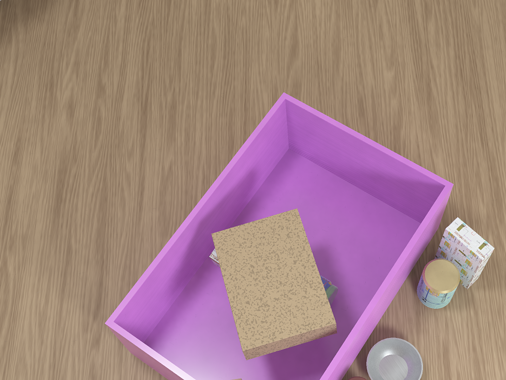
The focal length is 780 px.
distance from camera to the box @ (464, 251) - 154 cm.
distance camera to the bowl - 160 cm.
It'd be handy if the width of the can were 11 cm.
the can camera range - 156 cm.
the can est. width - 7 cm.
